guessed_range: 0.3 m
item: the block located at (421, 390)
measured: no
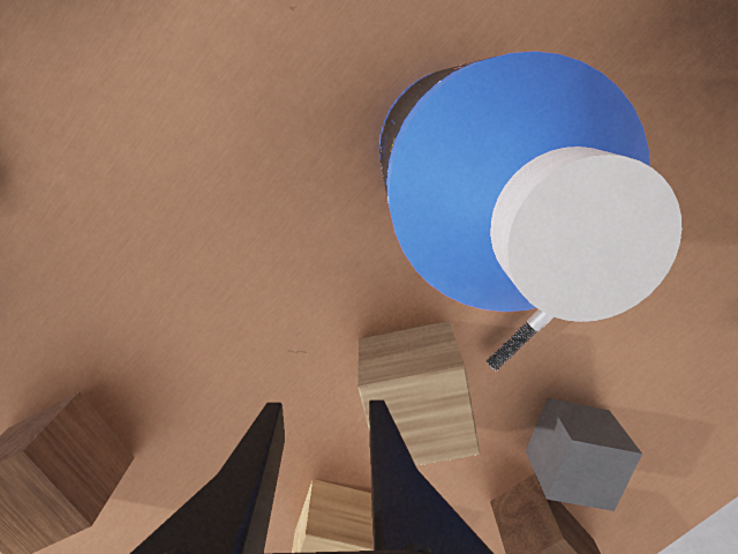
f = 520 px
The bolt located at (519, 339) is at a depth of 0.254 m.
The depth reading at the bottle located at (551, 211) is 0.088 m.
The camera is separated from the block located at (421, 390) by 0.224 m.
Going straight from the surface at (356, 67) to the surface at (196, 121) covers 0.075 m.
